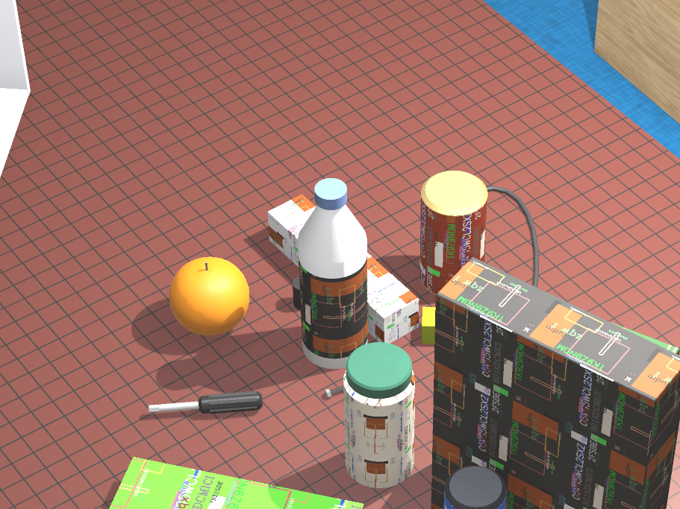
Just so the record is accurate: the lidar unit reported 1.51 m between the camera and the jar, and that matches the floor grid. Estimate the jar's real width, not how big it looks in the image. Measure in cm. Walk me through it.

Distance ≈ 151.0 cm (your figure)
Edge pixels: (344, 415), (413, 415)
Size in the image = 413 - 344 = 69 px
Focal length ≈ 2040 px
Actual size = distance × size in the image / focal length = 151.0 × 69 / 2040 = 5.1 cm
